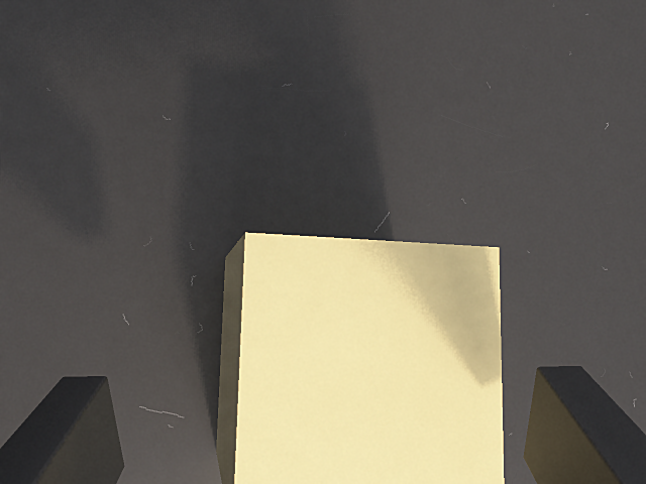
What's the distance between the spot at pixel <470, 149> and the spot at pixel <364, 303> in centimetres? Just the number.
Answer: 11
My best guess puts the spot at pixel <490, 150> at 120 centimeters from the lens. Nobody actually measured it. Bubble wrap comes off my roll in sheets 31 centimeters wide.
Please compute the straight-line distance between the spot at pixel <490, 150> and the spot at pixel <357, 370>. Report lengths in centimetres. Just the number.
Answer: 12
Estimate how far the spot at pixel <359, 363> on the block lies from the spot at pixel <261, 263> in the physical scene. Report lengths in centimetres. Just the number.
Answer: 3
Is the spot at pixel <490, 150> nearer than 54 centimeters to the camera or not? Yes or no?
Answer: Yes.
